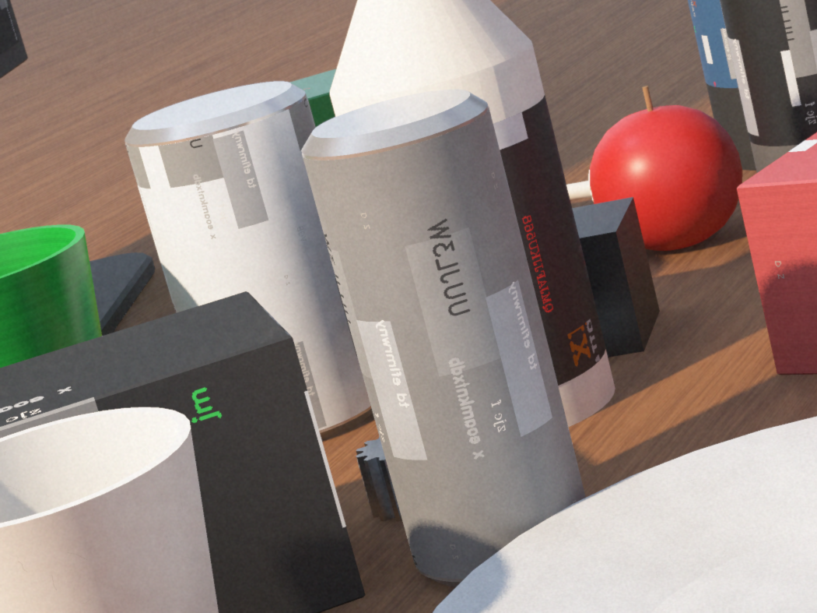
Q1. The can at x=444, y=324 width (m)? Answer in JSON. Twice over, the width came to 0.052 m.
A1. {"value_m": 0.052}

